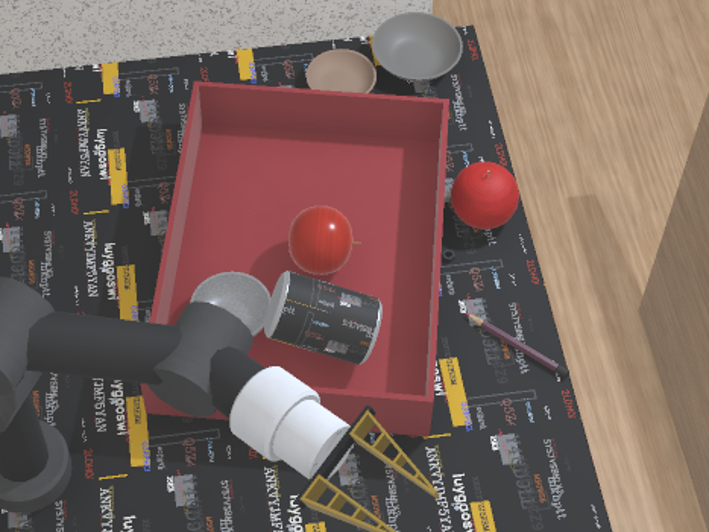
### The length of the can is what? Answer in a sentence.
The span of the can along its longest direction is 0.12 meters.

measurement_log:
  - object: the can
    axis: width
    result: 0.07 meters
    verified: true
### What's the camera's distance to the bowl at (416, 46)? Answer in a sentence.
The camera sees the bowl at (416, 46) at a depth of 1.86 meters.

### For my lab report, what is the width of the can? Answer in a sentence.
Width-wise, the can comes in at 0.07 meters.

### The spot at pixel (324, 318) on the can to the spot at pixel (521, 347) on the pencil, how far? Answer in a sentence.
In the real scene, the spot at pixel (324, 318) on the can and the spot at pixel (521, 347) on the pencil are separated by 0.22 meters, point to point.

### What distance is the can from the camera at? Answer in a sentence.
The can is at a depth of 1.54 meters.

